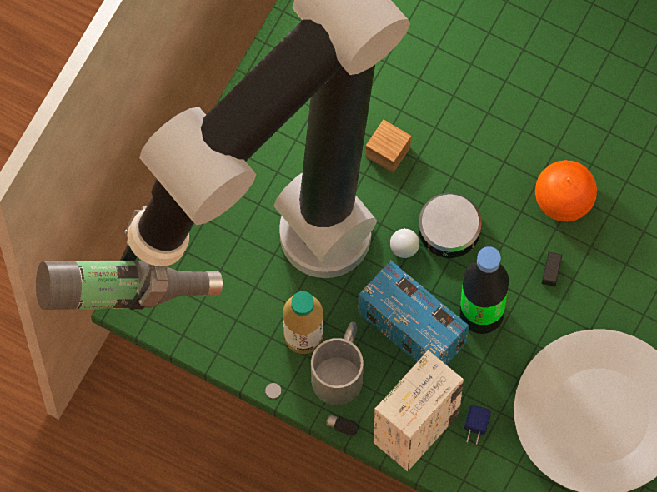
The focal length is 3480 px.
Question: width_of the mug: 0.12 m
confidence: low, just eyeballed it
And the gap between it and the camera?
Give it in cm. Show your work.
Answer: Actual span ≈ 6.9 cm
Endpoints: (311, 363), (363, 363)
Span in the image = 363 − 311 = 52 px
Distance = focal length × actual span / span in the image = 3480 × 6.9 / 52 = 461.8 cm
